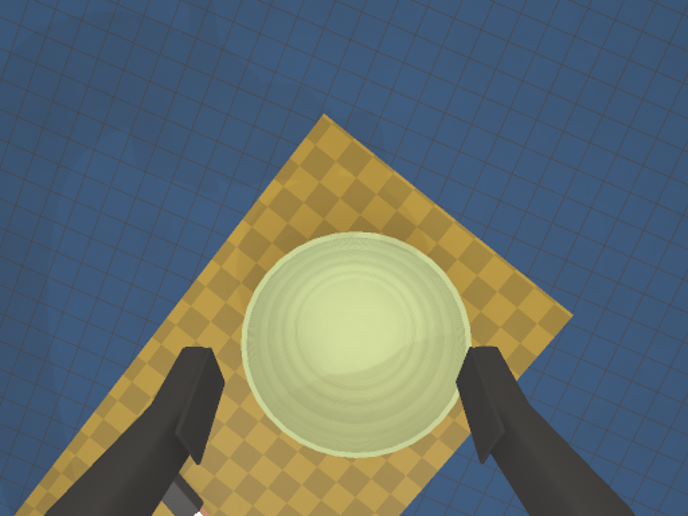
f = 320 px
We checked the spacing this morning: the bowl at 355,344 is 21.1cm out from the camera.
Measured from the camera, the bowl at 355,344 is 21.1cm away.
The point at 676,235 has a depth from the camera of 20.6cm.
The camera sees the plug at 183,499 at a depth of 21.6cm.
